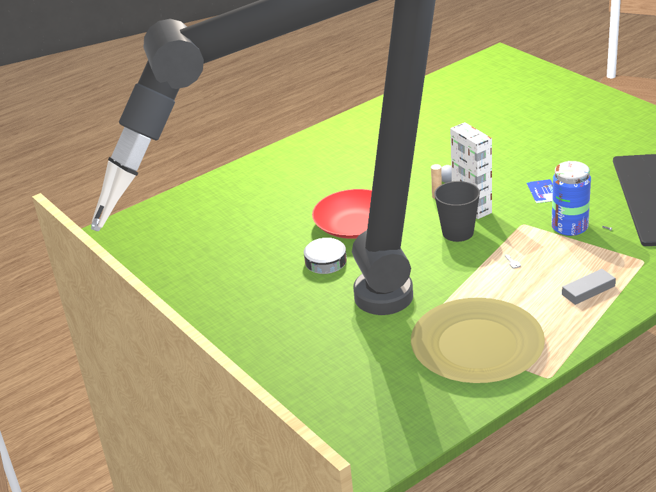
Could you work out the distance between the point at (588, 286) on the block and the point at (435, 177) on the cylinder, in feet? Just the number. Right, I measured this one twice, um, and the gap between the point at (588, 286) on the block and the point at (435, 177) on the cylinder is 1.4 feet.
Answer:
1.4
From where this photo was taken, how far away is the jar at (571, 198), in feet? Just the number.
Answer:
6.9
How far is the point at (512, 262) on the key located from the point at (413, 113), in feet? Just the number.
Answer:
1.4
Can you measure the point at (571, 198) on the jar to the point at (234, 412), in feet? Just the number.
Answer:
2.5
